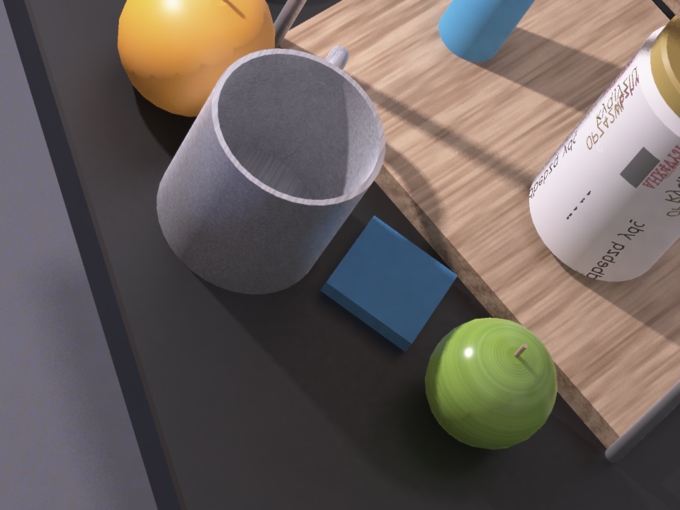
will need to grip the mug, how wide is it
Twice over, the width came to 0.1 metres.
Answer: 0.1 metres
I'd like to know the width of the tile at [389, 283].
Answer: 0.06 metres
